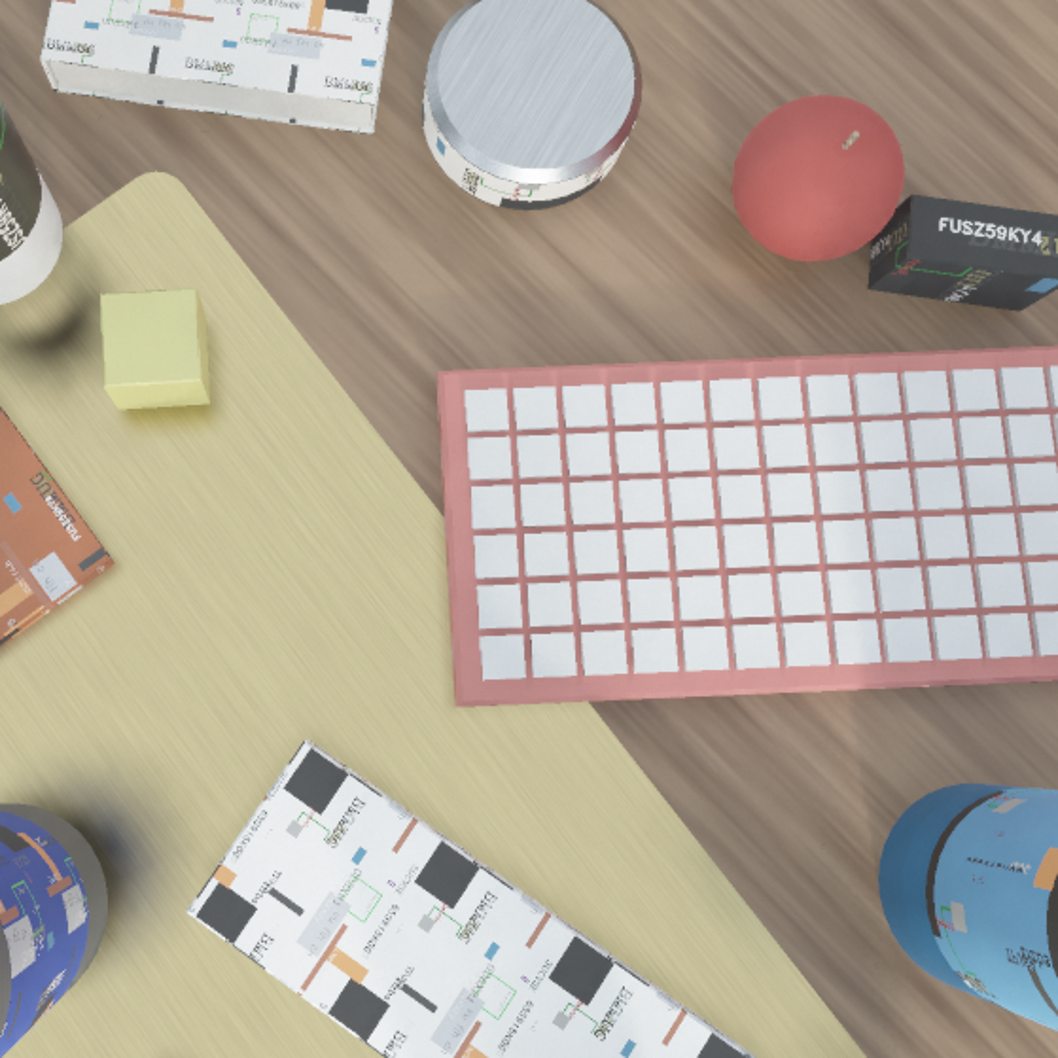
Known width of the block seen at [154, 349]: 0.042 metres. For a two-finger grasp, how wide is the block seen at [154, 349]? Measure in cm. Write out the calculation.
Actual size ~ 4.2 cm (as stated)
So the width is 4.2 cm.
